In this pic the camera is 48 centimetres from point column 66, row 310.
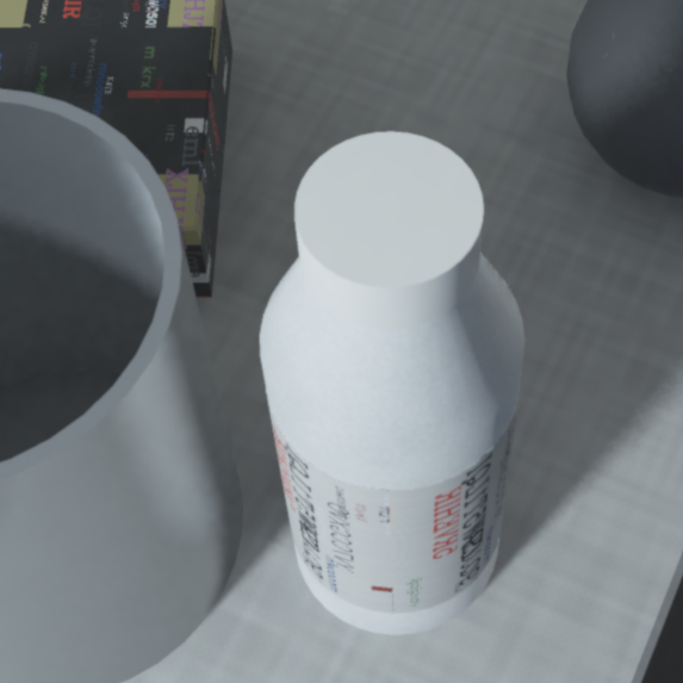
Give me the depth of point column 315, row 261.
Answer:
approx. 31.8 centimetres
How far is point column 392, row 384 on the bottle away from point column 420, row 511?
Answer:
approx. 5.7 centimetres
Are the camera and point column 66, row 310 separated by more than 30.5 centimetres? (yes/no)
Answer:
yes
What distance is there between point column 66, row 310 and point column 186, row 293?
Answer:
approx. 12.4 centimetres
